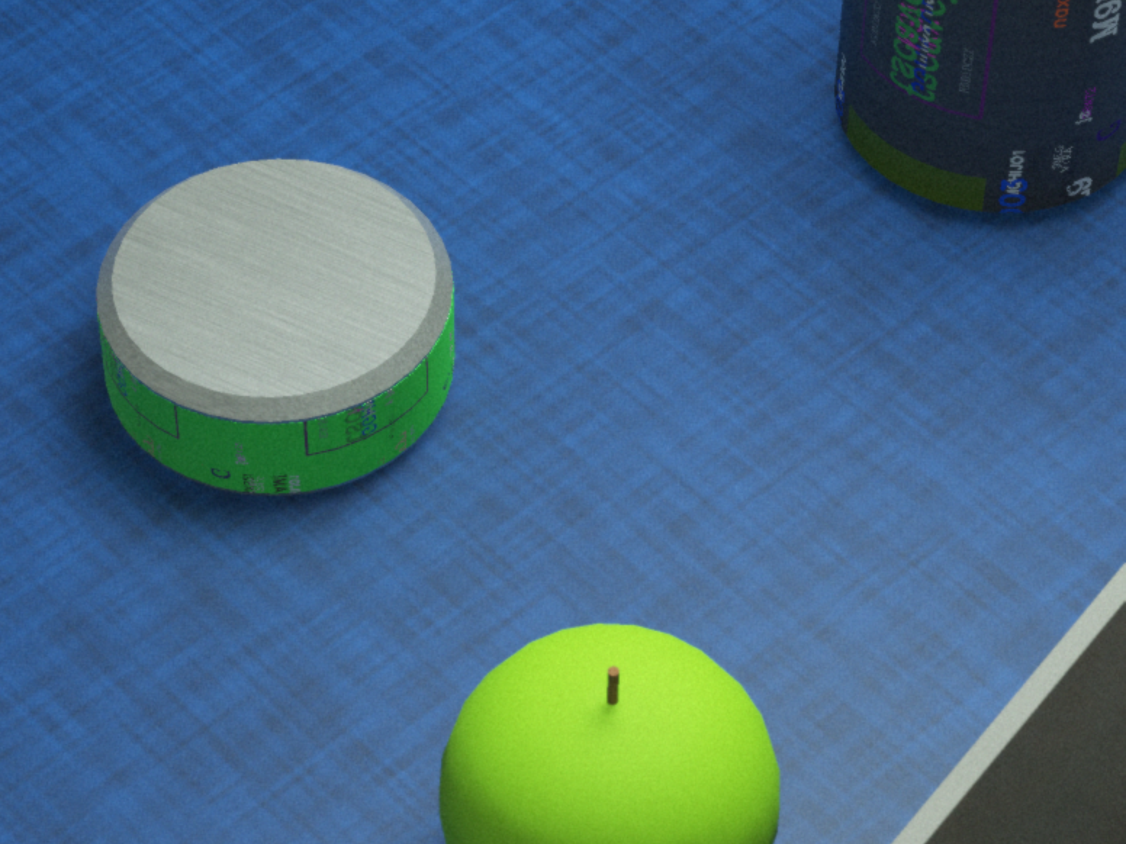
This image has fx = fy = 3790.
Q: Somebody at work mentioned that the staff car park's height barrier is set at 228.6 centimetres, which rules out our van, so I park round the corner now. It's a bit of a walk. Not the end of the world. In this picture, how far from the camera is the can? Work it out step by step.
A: Actual size ≈ 8.3 cm
Endpoints: (99, 327), (453, 327)
Size in the image = 453 - 99 = 354 px
Depth = focal length * actual size / size in the image = 3790 * 8.3 / 354 = 88.9 cm
